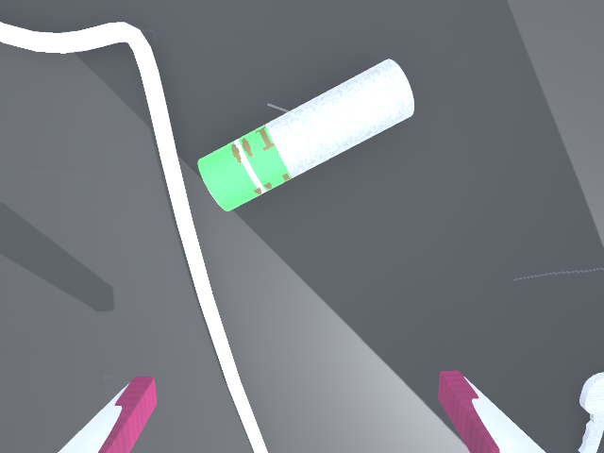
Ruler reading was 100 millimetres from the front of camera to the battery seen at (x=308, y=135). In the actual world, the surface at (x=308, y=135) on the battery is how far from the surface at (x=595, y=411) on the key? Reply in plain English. 186 millimetres
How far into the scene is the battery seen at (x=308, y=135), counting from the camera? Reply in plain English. That's 100 millimetres.
